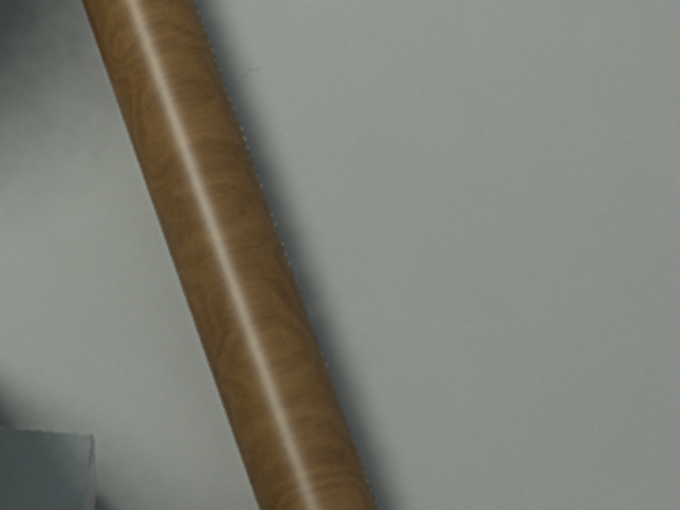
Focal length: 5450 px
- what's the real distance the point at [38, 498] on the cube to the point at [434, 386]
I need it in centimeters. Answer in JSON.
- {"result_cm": 10}
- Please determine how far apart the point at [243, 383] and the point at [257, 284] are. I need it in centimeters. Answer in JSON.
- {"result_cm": 2.4}
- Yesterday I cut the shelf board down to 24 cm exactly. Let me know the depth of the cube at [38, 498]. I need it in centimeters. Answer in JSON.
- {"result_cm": 118}
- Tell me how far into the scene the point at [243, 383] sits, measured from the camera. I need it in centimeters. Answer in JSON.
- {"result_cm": 119.9}
